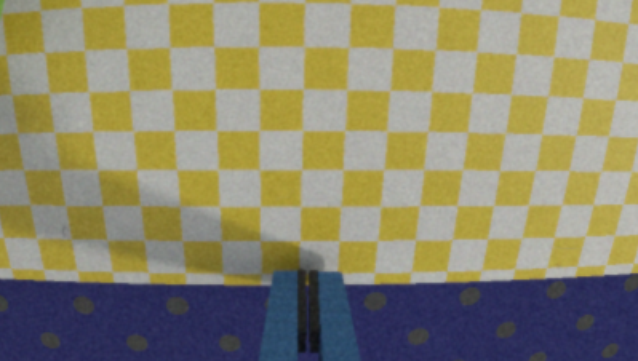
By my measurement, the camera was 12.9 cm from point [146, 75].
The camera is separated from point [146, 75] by 12.9 cm.
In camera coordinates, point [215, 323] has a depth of 16.2 cm.
